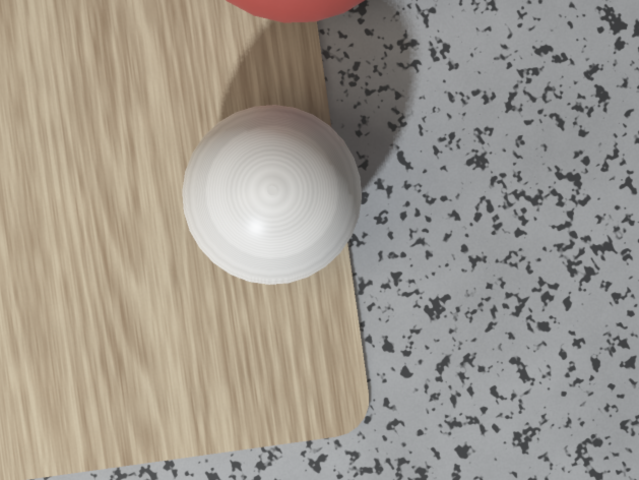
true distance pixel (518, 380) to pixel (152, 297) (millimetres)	123
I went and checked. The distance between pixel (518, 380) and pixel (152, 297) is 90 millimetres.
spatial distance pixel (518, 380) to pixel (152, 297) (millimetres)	90
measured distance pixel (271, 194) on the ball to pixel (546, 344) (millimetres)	86
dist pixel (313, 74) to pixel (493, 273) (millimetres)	64
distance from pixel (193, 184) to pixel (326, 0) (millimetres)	51
